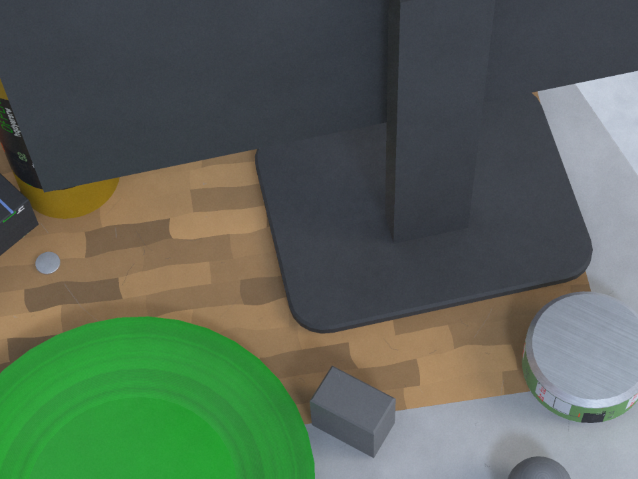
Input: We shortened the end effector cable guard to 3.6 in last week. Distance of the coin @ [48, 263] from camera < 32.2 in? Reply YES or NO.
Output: NO.
